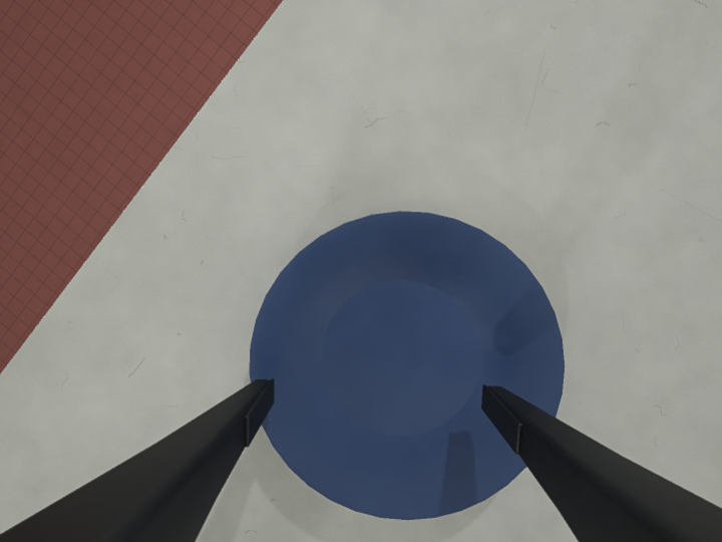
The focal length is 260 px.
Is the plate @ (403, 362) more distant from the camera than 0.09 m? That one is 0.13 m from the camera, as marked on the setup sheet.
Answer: yes
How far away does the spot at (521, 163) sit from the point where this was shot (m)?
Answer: ~0.13 m
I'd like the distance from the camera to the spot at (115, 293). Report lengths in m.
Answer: ~0.14 m
